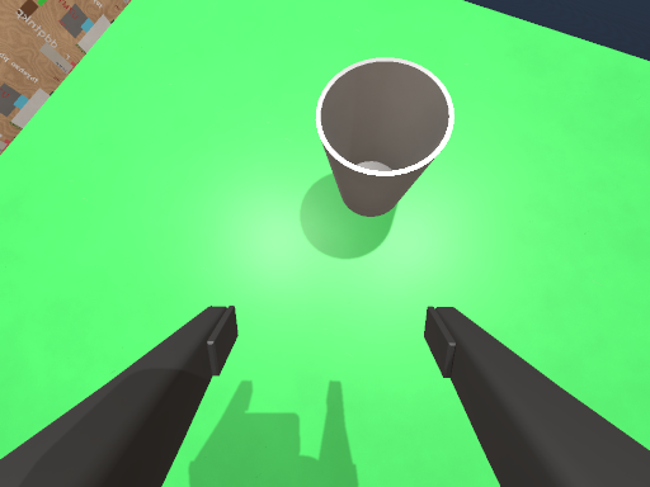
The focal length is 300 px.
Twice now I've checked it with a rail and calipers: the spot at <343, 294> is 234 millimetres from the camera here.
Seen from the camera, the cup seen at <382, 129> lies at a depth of 220 millimetres.
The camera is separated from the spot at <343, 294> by 234 millimetres.
